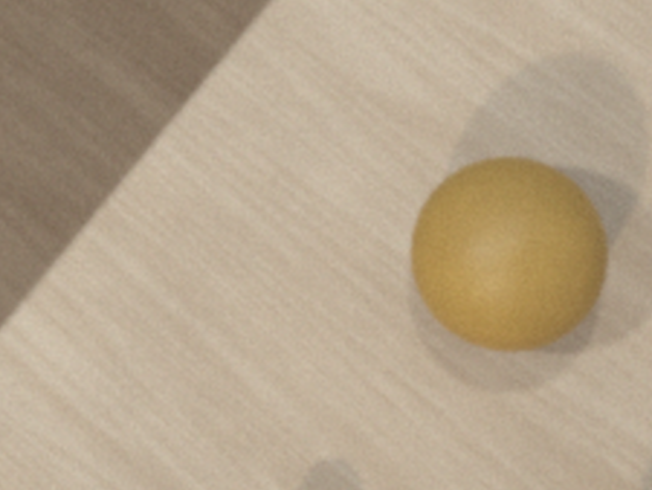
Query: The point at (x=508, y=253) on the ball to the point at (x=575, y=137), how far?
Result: It comes to 74 mm.
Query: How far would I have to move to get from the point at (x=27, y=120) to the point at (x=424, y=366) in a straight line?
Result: Straight line: 933 mm.
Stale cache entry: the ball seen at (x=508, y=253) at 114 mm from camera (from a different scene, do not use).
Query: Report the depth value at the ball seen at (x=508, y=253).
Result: About 385 mm from the camera.
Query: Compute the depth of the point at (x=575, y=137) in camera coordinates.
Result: Estimated at 442 mm.
